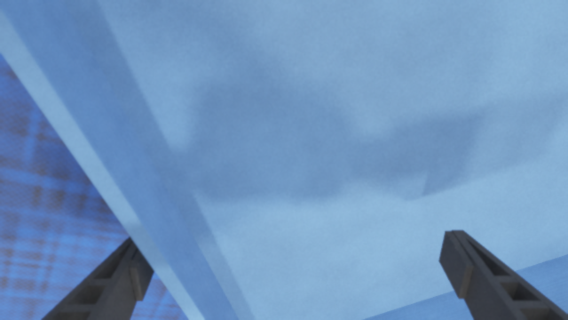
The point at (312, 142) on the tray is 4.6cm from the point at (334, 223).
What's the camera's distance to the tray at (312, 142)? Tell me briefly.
Depth: 14.9cm.
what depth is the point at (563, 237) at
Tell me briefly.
22.4cm from the camera.
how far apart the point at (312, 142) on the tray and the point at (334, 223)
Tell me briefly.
Using the given value, 4.6cm.
